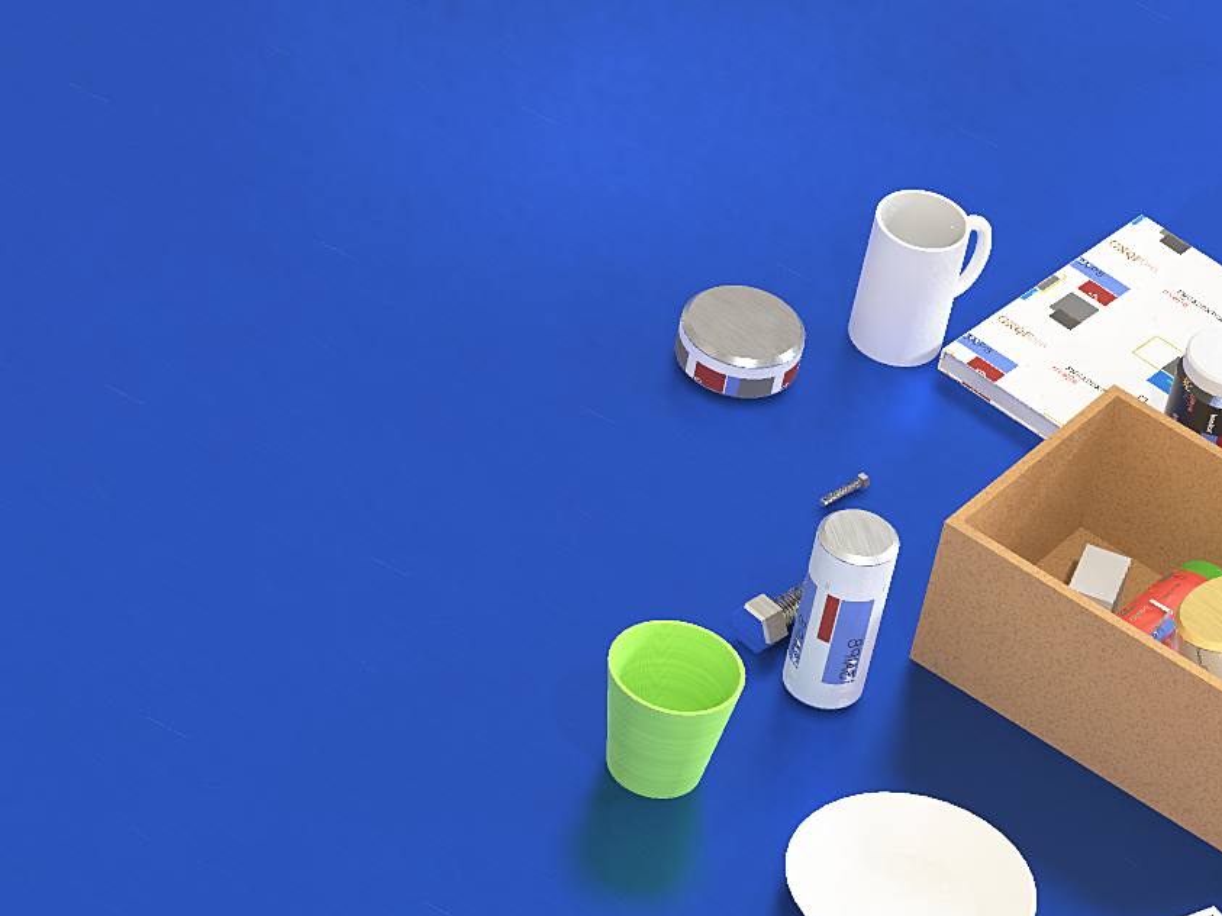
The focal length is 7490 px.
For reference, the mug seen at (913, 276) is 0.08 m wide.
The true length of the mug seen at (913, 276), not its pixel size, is 0.13 m.
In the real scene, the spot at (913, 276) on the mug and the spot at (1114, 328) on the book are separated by 0.19 m, point to point.
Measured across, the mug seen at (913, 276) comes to 0.08 m.
